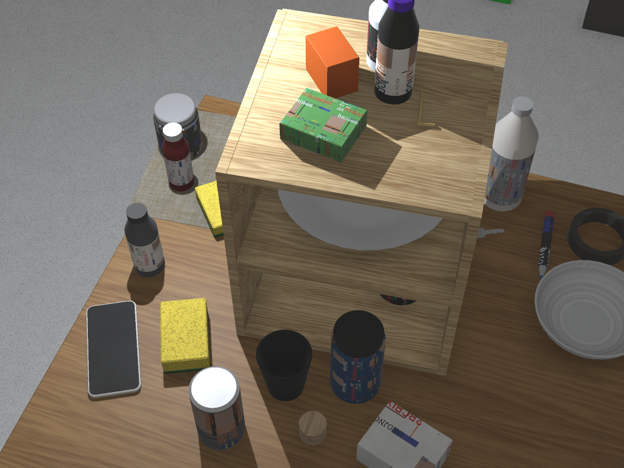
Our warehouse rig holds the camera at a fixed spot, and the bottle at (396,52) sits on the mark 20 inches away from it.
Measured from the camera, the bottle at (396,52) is 20 inches away.
